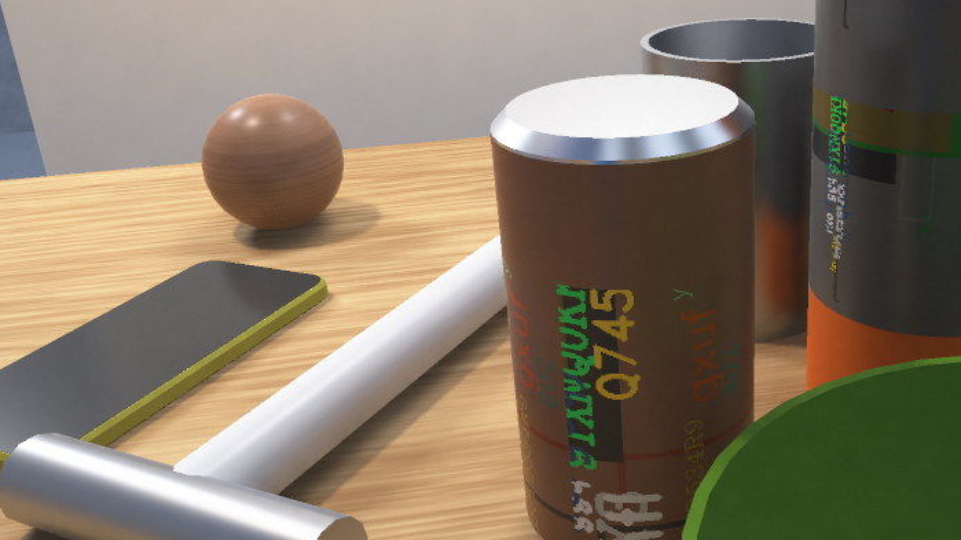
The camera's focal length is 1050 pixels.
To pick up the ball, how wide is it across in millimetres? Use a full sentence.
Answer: The ball measures 64 millimeters across.
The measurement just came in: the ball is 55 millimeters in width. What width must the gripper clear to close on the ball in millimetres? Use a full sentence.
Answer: The physical width of the ball comes out to 55 millimeters.
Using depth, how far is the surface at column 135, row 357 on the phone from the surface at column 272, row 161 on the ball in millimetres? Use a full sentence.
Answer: Taking depth into account, the surface at column 135, row 357 on the phone and the surface at column 272, row 161 on the ball are 111 millimeters apart.
